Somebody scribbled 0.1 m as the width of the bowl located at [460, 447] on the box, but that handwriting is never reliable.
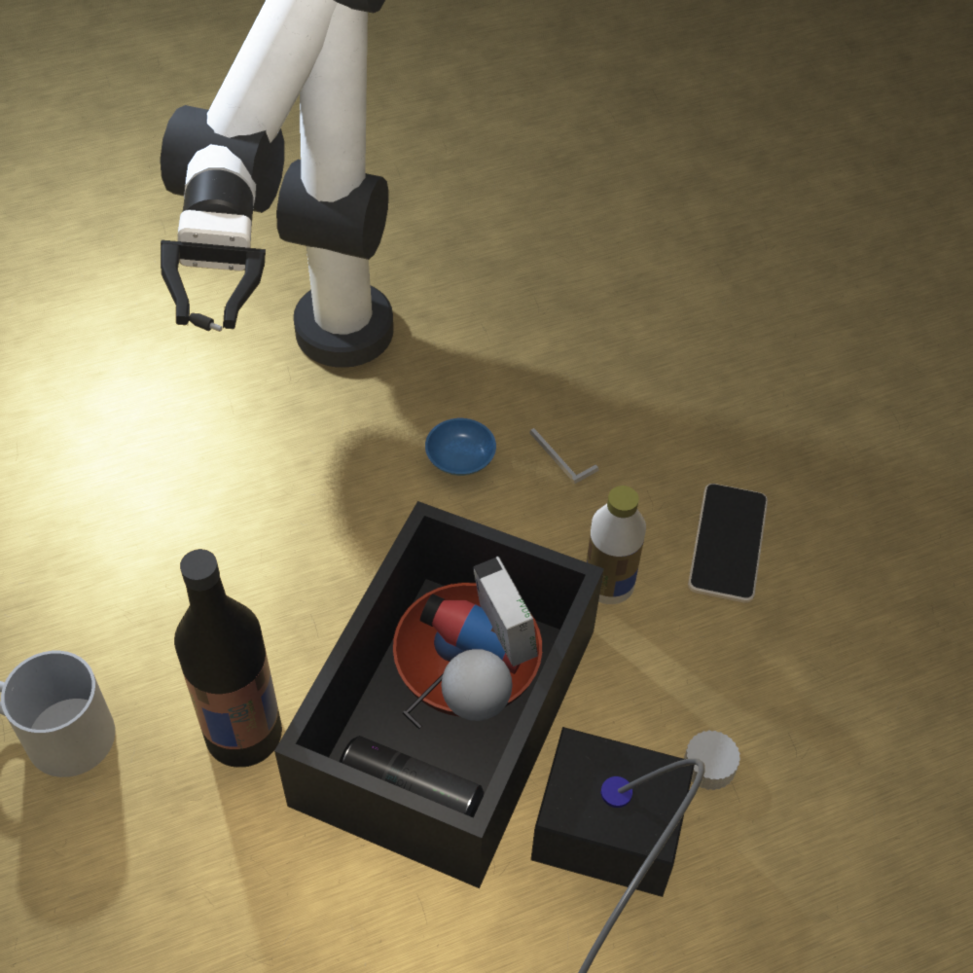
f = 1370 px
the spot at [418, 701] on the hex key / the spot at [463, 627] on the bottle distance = 0.08 m
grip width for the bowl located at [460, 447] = 0.08 m
